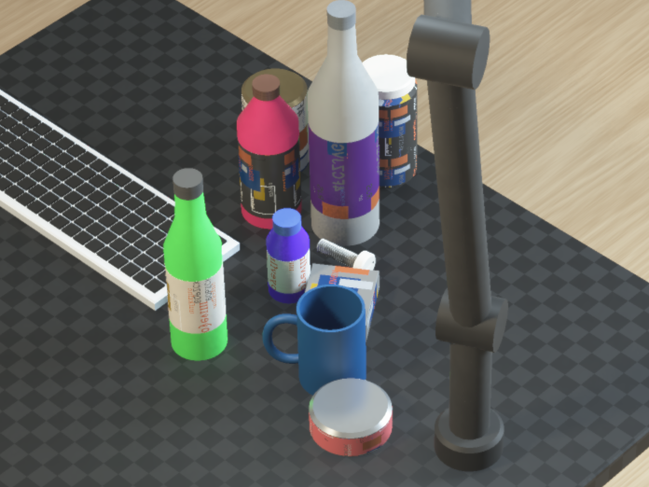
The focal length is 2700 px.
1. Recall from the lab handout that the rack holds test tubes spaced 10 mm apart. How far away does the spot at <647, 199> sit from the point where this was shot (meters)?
4.01
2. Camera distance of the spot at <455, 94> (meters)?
2.3
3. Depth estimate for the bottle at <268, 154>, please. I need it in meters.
2.93
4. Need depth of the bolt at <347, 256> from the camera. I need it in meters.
2.94
